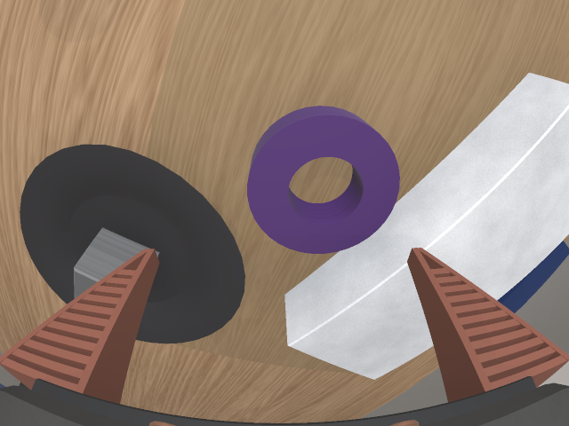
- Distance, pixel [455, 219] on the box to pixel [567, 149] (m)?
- 0.071 meters
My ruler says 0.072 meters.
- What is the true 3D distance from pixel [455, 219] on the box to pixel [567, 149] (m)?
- 0.072 meters
